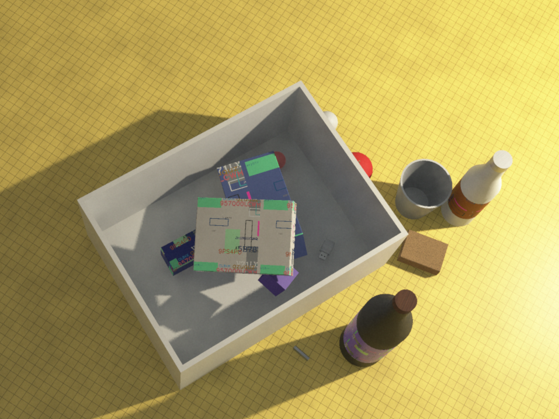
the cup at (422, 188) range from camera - 5.2 ft.
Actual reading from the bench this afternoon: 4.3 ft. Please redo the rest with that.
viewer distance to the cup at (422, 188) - 4.3 ft.
